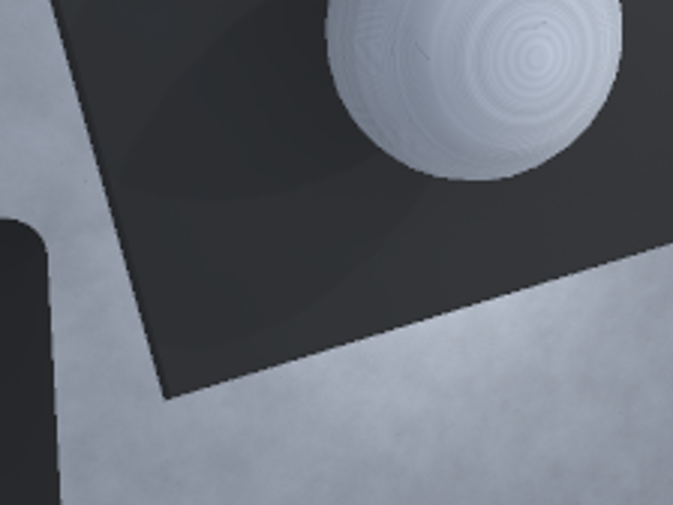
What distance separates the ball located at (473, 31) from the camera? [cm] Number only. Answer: 20.1
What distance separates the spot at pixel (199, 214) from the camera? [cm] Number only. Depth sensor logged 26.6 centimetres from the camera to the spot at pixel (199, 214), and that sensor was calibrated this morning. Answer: 26.6
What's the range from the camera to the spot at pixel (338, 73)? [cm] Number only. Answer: 22.6
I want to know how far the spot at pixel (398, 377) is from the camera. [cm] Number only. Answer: 135.1
